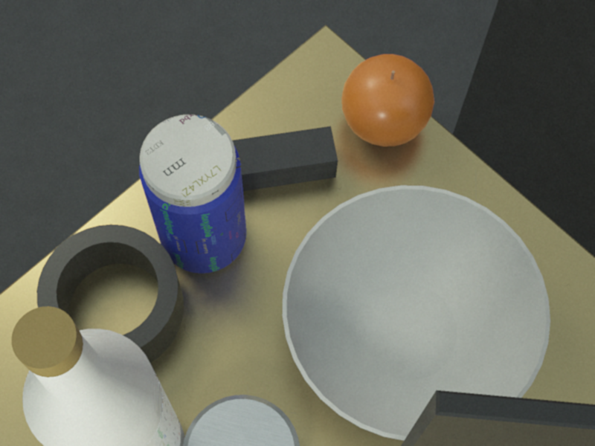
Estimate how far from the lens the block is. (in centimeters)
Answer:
79.1
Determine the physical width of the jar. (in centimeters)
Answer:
6.7
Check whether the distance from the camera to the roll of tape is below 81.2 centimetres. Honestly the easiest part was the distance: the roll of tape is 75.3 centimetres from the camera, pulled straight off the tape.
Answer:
yes
